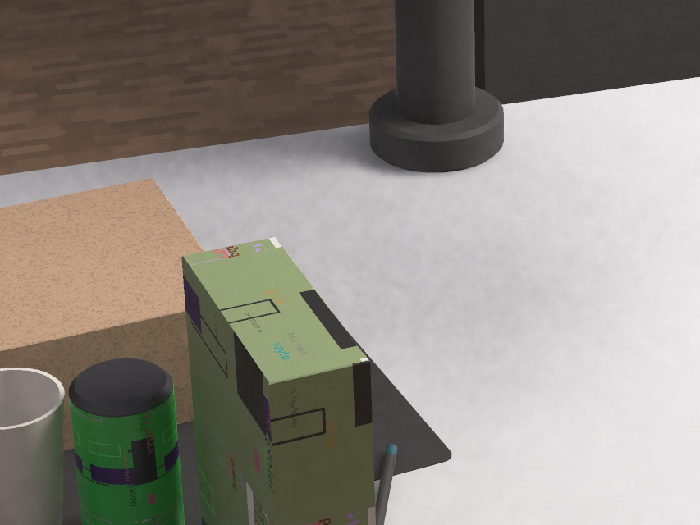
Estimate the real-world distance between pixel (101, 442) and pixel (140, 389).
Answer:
about 0.04m
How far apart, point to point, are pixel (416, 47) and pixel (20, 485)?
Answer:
about 0.63m
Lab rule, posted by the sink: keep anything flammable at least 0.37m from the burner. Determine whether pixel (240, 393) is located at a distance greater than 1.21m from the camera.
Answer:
yep
